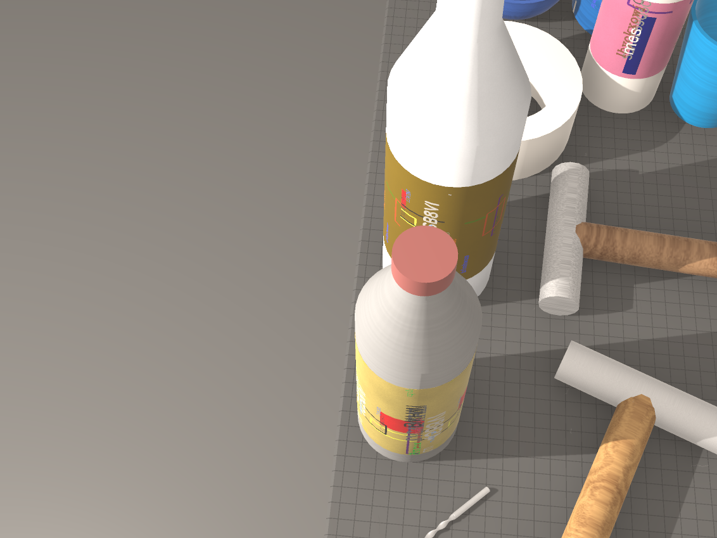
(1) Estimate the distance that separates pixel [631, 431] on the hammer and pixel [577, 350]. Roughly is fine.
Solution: Around 0.06 metres.
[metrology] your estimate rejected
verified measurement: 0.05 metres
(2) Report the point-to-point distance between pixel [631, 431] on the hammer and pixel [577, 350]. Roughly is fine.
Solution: 0.05 metres
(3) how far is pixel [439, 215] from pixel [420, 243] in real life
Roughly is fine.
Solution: 0.09 metres
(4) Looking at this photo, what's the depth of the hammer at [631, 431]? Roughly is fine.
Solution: That's 0.47 metres.
